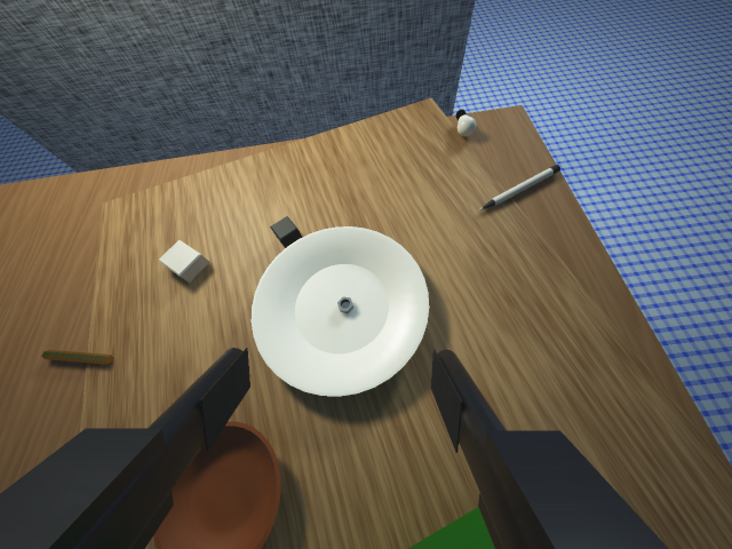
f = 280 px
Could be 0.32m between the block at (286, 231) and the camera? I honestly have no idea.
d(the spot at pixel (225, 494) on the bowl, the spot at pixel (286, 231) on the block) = 0.217m.
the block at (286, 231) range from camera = 0.282m.
